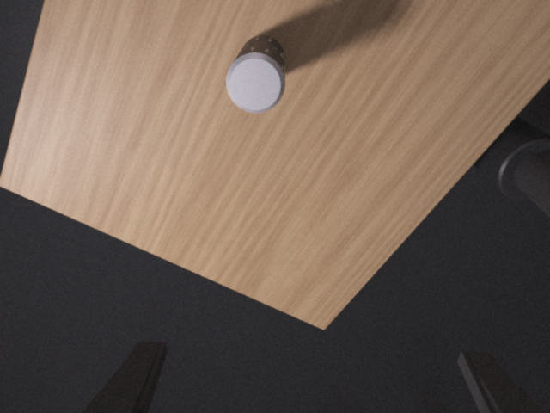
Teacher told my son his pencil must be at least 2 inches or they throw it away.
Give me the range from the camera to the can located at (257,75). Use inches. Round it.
Somewhere near 14 inches.

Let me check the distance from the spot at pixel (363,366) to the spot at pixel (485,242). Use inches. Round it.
Around 34 inches.

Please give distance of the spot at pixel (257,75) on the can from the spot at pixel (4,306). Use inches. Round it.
Close to 81 inches.

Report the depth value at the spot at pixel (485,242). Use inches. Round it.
Its depth is about 64 inches.

